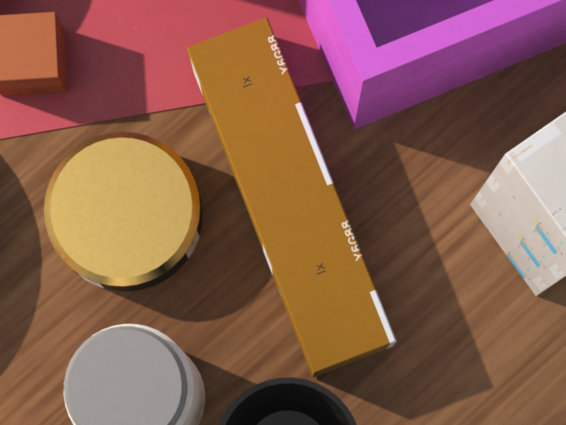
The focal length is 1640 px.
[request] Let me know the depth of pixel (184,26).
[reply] roughly 0.94 meters
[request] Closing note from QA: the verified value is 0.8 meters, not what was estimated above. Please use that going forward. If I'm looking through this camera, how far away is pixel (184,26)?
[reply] 0.8 meters
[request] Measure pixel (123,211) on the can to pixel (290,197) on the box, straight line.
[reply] roughly 0.08 meters
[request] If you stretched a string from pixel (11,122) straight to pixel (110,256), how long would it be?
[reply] roughly 0.09 meters
